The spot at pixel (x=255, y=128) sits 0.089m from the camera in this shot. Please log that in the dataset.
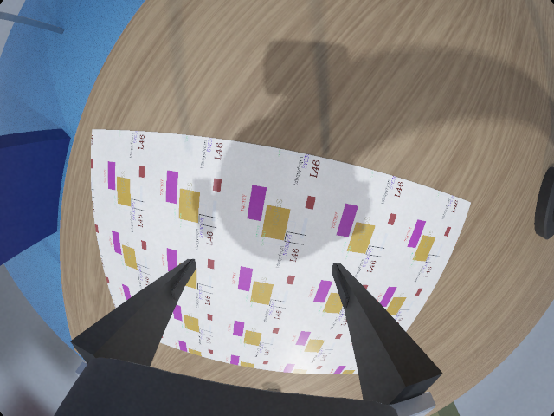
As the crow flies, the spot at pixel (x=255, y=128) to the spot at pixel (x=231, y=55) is 0.038m.
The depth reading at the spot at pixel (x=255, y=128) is 0.089m.
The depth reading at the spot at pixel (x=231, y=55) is 0.079m.
